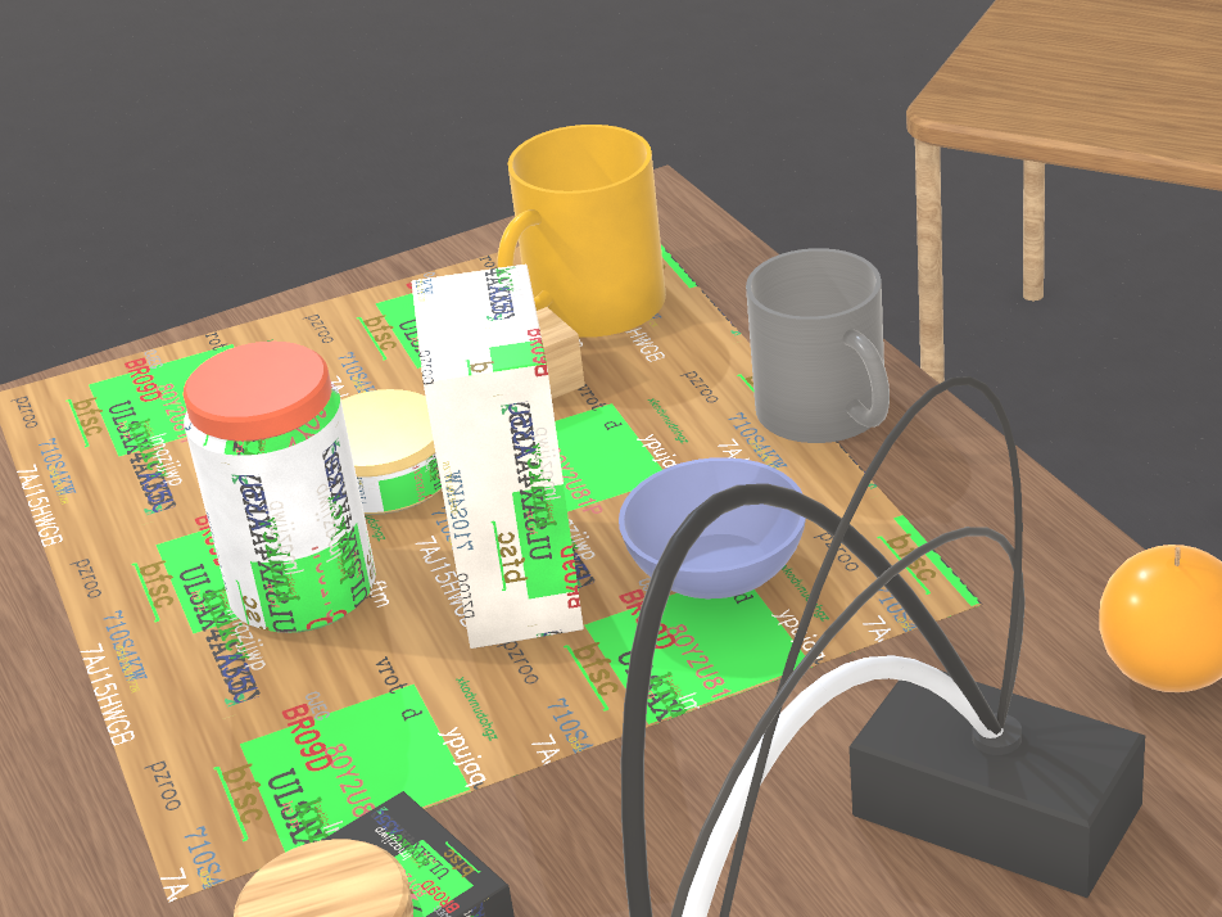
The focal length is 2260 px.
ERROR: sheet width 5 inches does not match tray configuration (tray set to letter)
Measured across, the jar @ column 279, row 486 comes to 3 inches.
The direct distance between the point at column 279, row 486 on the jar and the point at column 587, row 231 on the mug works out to 12 inches.
